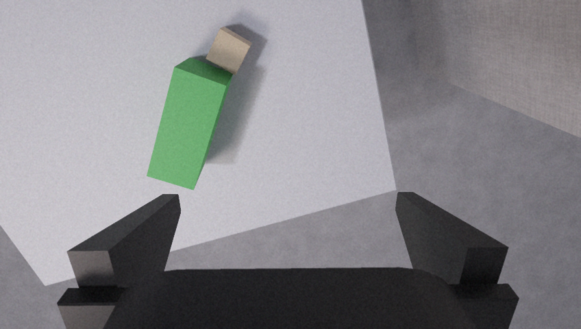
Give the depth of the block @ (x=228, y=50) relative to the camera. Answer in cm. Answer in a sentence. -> The block @ (x=228, y=50) sits about 39.7 cm away.
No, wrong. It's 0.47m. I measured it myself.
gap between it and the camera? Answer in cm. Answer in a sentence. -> No need to estimate: it's 47 cm.
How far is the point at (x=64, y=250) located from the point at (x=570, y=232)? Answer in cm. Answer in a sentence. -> I get 193 cm.
